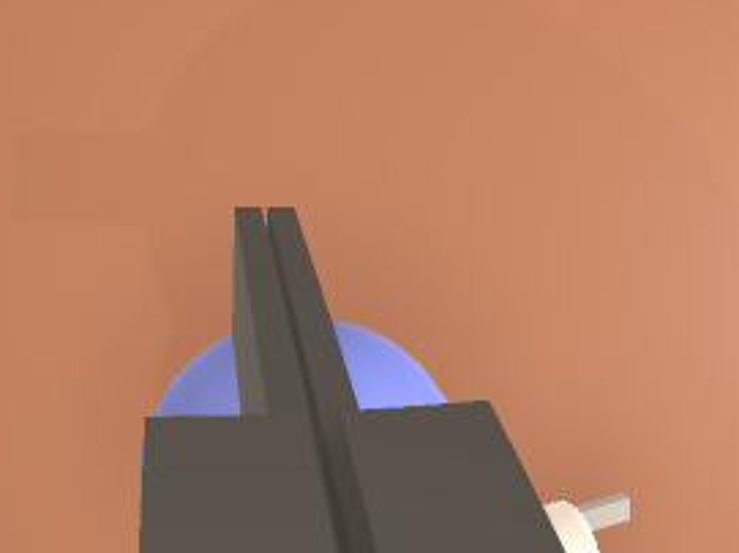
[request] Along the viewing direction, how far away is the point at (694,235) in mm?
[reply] The camera sees the point at (694,235) at a depth of 205 mm.
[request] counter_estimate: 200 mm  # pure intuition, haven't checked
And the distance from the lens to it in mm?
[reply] The point at (694,235) is at a depth of 205 mm.
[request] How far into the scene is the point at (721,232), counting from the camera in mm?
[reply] Along the camera's viewing axis, the point at (721,232) is 206 mm out.
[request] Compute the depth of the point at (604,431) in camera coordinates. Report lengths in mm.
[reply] Seen from the camera, the point at (604,431) lies at a depth of 208 mm.
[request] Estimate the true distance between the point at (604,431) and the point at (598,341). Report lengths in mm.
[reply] Measured point to point, the point at (604,431) and the point at (598,341) are 24 mm apart.
